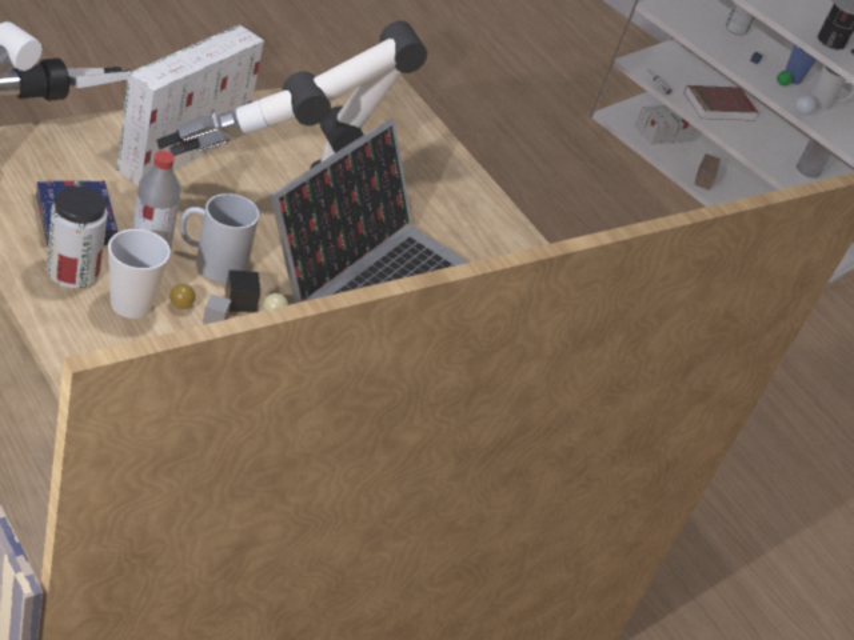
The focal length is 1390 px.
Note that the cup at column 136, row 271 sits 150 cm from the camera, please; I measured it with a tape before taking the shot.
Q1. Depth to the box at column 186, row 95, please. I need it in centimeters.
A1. 169

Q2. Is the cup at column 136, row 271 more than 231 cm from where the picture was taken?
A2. no

